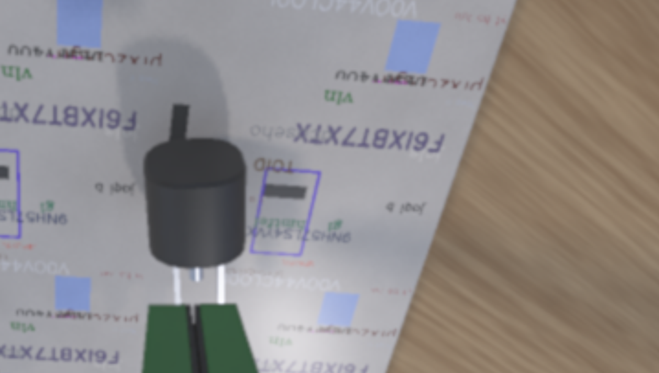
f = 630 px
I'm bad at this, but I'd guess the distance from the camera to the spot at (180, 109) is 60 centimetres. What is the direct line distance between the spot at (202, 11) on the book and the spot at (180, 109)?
2.8 centimetres

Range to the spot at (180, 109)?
17.6 centimetres

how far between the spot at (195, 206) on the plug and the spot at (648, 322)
19.2 centimetres

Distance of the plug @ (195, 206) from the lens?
15.7 centimetres

